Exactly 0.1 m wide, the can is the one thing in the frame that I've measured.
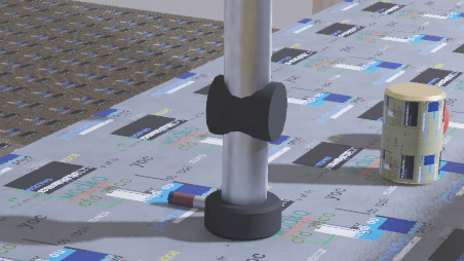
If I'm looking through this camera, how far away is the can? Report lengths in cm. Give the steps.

Physical size = 10.0 cm (as stated)
Edges: (382, 132), (441, 136)
Size in the image = √((441 - 382)² + (136 - 132)²) = 59 px
Focal length ≈ 1460 px
Distance = focal length · physical size / size in the image = 1460 · 10.0 / 59 = 247.5 cm
